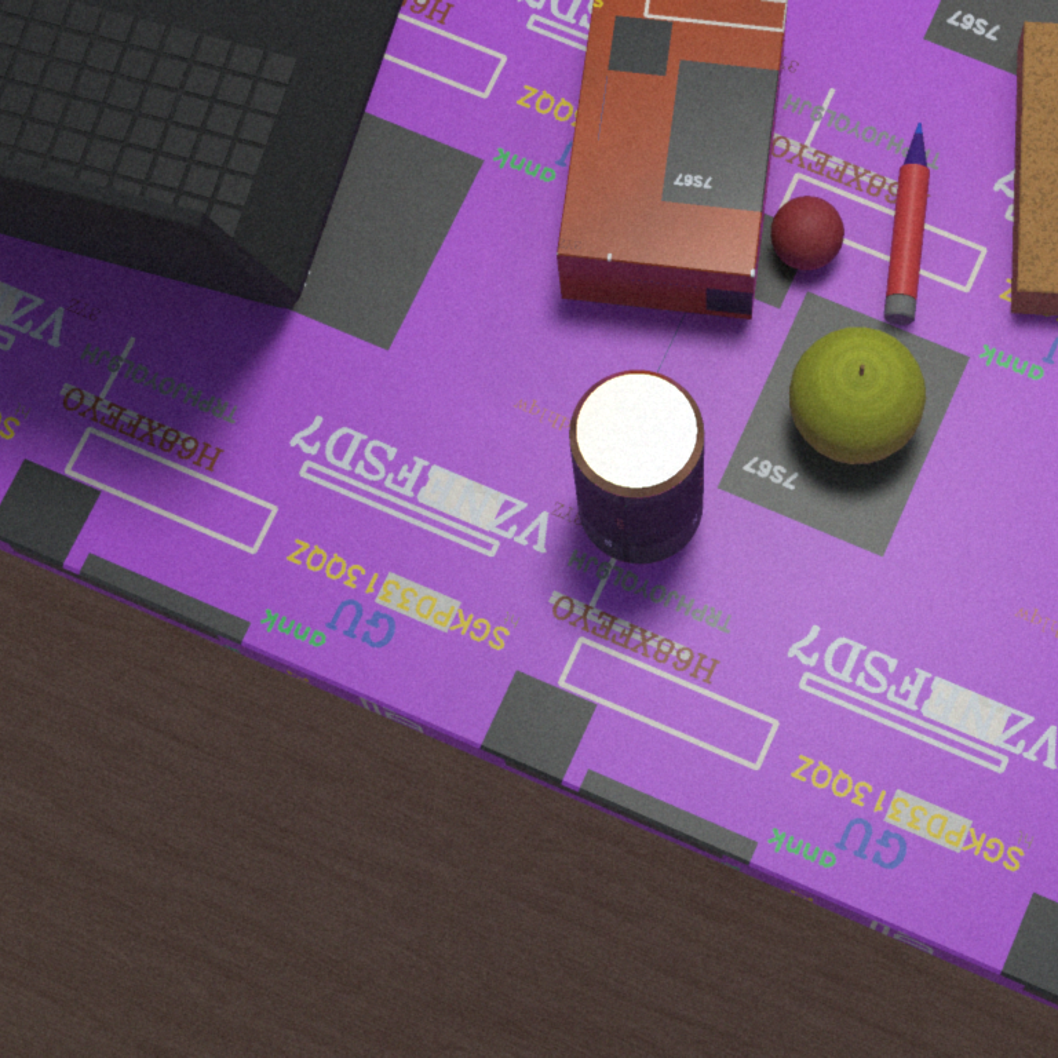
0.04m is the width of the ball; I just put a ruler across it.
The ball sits 1.47m from the camera.
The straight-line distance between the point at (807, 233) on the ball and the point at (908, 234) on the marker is 0.06m.
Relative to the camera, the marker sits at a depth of 1.49m.
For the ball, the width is 0.04m.
